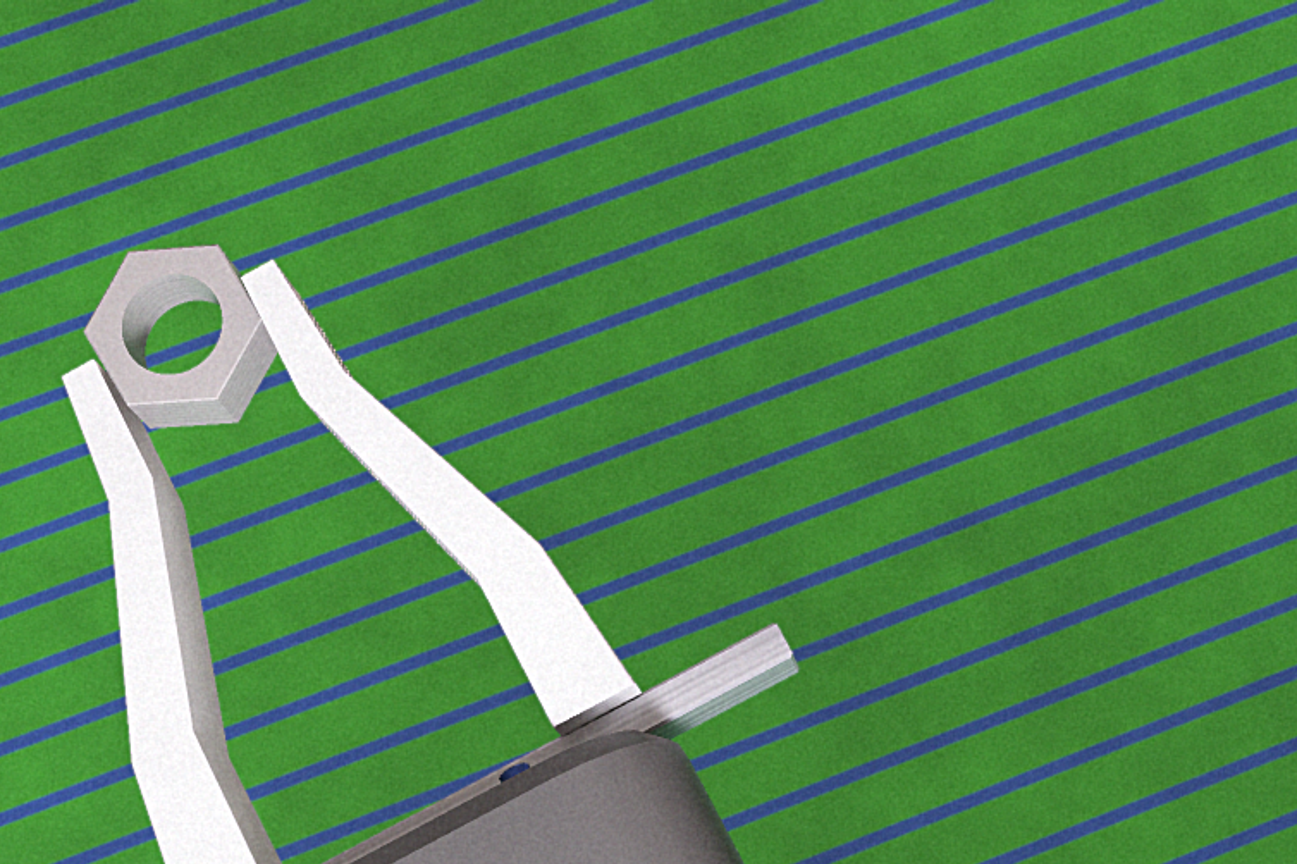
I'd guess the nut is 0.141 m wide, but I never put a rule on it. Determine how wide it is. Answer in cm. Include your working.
Distance from the camera ≈ 54.9 cm
Endpoints: (113, 378), (250, 297)
Span in pixels = √((250 − 113)² + (378 − 297)²) = 159 px
Focal length ≈ 3460 px
Physical span = distance from the camera × span in pixels / focal length = 54.9 × 159 / 3460 = 2.5 cm
